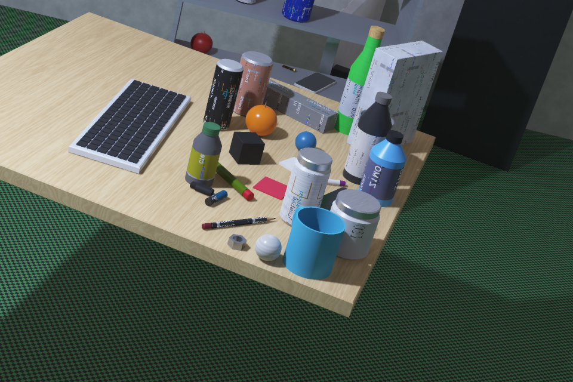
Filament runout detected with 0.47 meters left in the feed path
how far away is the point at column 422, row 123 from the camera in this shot 4 meters.
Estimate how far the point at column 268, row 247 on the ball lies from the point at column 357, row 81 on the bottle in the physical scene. They're about 0.61 meters apart.
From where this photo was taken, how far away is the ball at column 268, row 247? Estimated at 1.64 meters.
